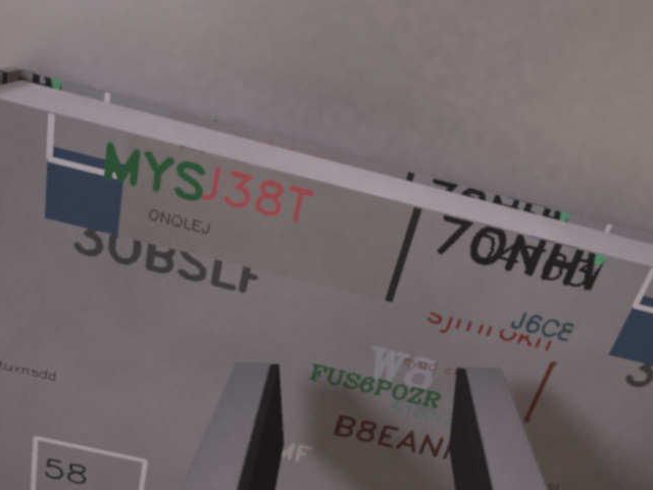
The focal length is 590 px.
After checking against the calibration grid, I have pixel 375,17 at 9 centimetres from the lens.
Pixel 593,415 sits 9 centimetres from the camera.
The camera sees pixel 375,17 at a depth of 9 centimetres.
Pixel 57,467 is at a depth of 11 centimetres.
